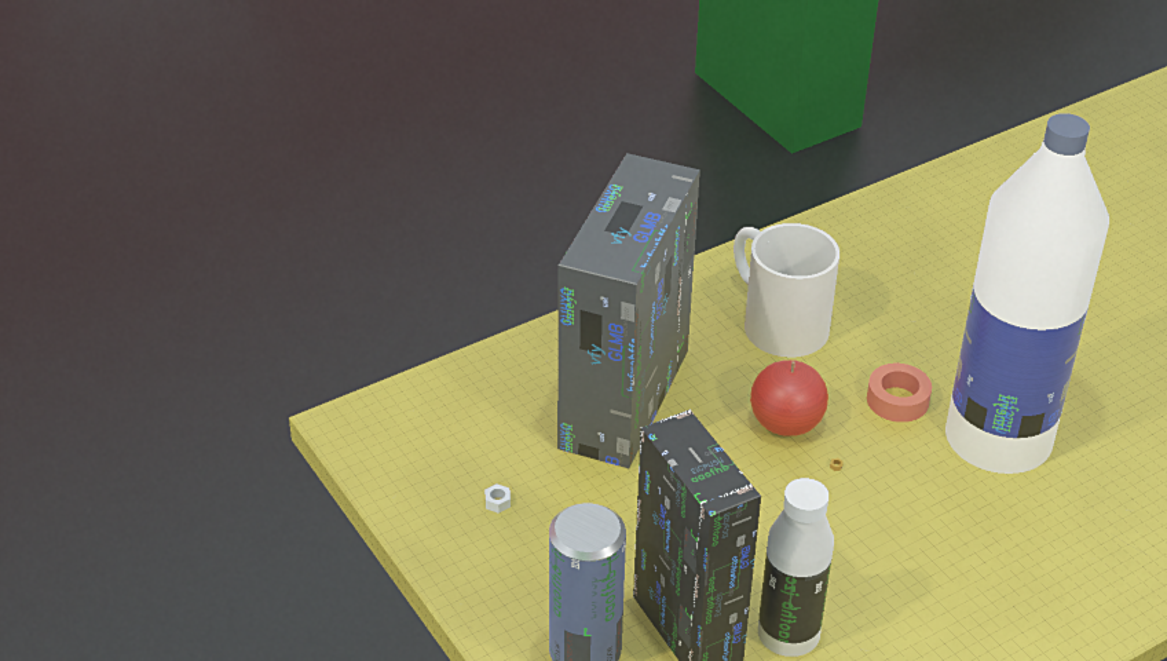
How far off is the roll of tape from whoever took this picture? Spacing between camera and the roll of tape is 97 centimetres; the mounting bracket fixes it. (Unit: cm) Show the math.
Distance from the camera = 97.0 cm (your figure)
No estimate is needed, so the answer is 97.0 cm.
